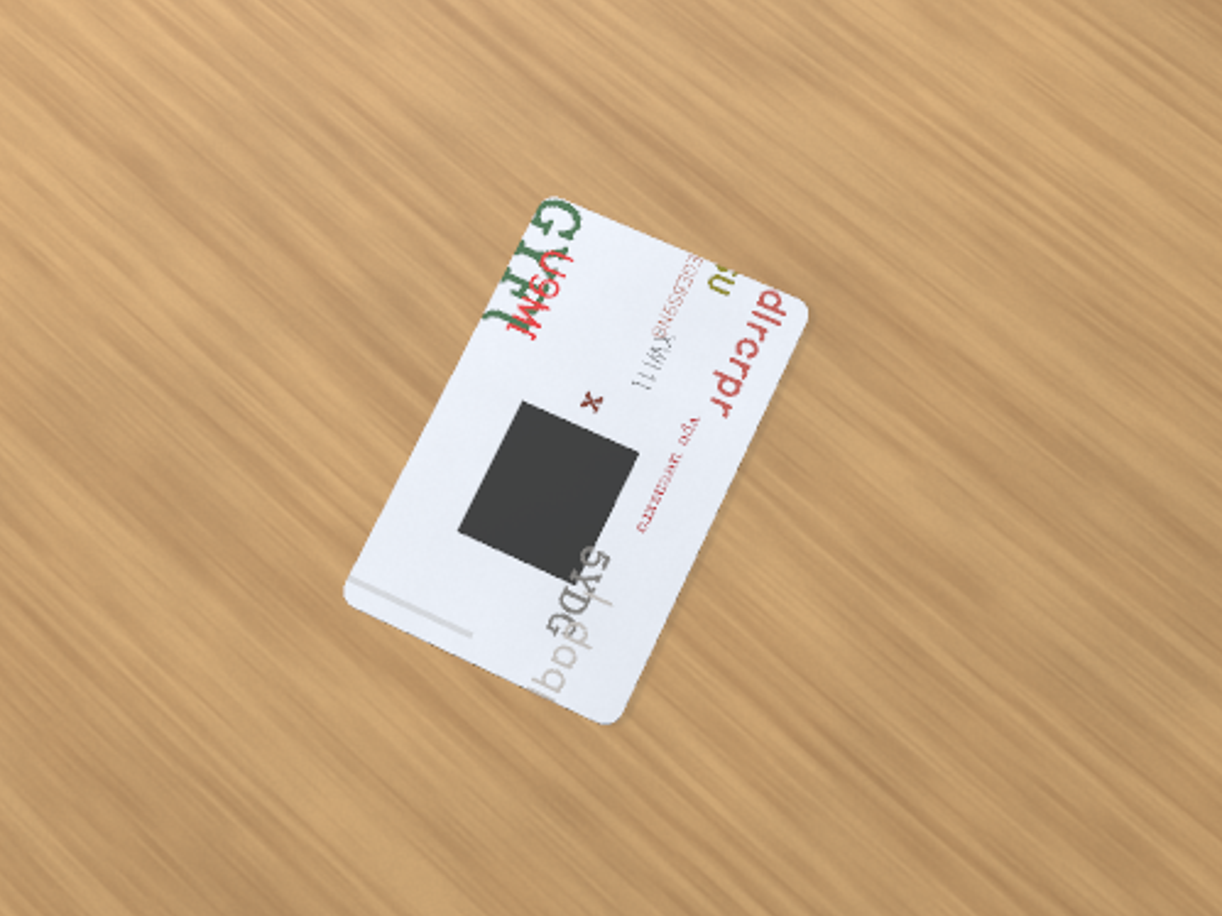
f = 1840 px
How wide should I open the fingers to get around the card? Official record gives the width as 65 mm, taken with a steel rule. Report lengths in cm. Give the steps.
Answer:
Real span ~ 6.5 cm, as given
There's nothing to calculate: the width is 6.5 cm.
